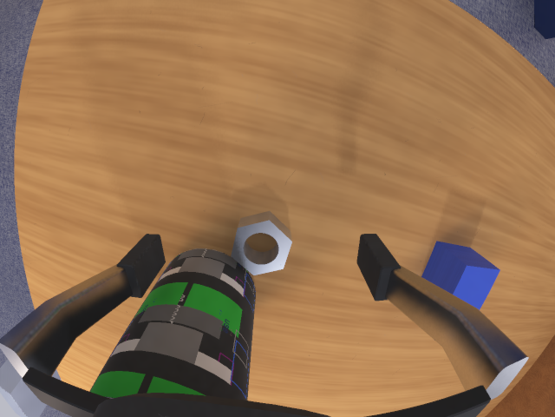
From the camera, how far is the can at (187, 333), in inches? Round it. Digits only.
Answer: 4
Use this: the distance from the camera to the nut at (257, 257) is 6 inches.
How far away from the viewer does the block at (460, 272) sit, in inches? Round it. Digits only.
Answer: 5
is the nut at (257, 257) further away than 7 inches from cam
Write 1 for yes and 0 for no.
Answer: 0
